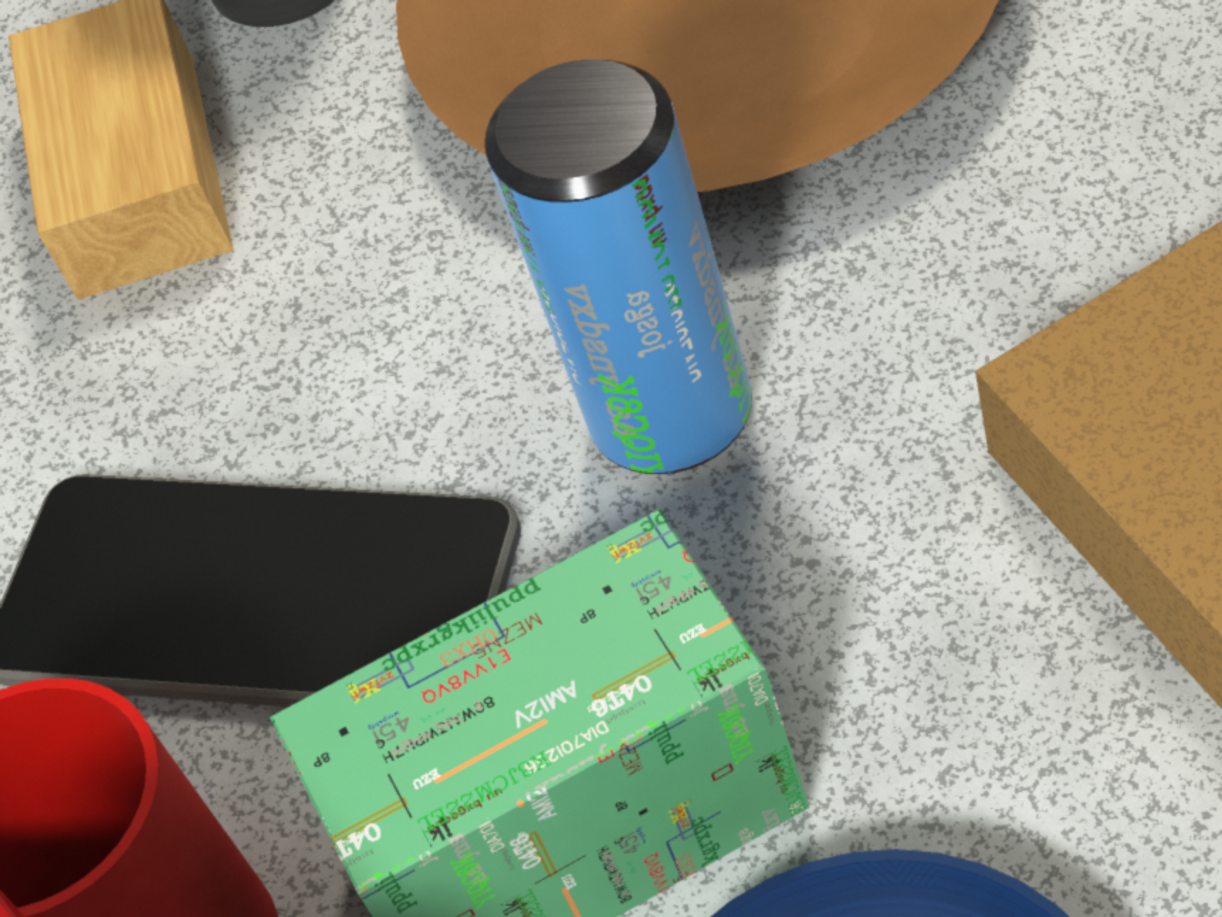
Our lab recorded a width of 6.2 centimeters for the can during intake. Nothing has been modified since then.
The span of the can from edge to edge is 6.2 centimeters.
